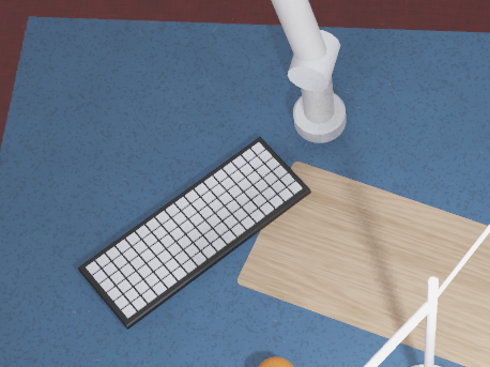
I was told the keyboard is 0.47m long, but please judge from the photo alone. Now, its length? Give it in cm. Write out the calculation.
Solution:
Distance from the camera ≈ 209.5 cm
Edges: (102, 298), (284, 163)
Size in the image = √((284 - 102)² + (298 - 163)²) = 227 px
Focal length ≈ 1340 px
Physical size = distance from the camera · size in the image / focal length = 209.5 · 227 / 1340 = 35.5 cm
